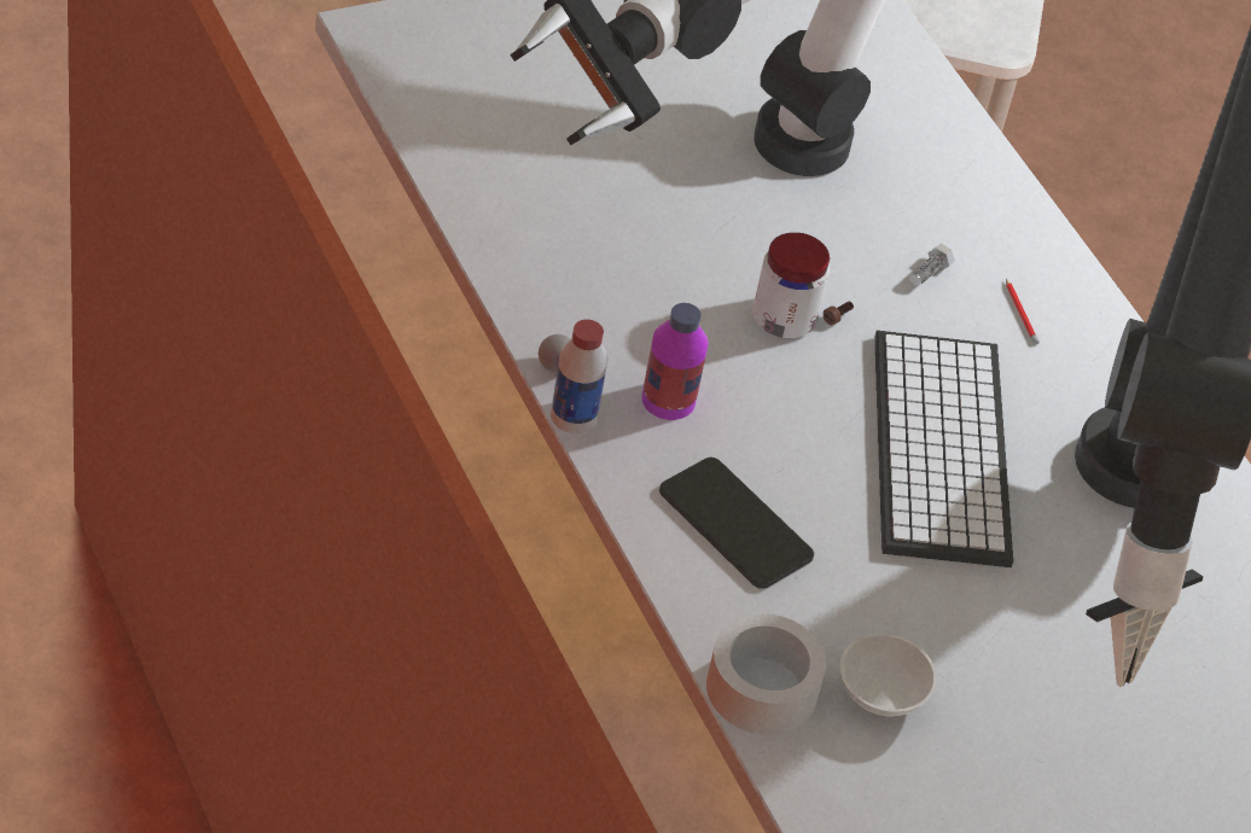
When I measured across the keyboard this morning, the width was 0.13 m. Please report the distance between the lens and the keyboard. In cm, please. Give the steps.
Physical size ≈ 13.0 cm (as stated)
Opposite edges: (878, 450), (1003, 446)
Size in the image = √((1003 − 878)² + (450 − 446)²) = 125 px
Focal length ≈ 2960 px
Depth = focal length × physical size ÷ size in the image = 2960 × 13.0 ÷ 125 = 307.8 cm
